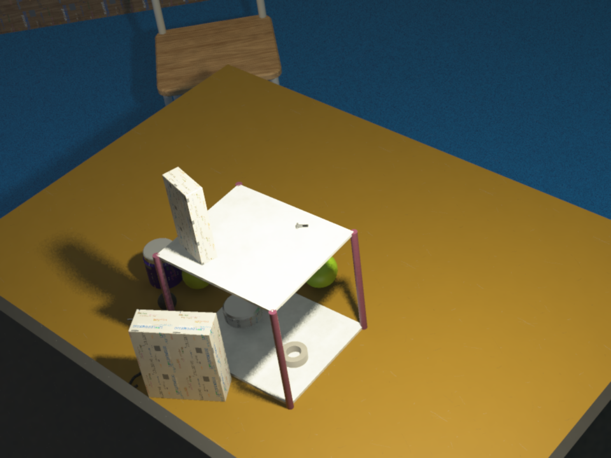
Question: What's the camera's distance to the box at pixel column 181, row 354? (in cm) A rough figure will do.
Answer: 212

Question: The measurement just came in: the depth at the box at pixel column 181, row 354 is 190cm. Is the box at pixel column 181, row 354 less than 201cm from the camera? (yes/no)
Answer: yes

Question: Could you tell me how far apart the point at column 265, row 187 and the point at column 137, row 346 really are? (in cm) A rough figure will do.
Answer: 63

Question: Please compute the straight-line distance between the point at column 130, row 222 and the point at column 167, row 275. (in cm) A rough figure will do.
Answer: 26

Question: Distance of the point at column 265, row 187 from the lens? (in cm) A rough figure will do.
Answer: 243

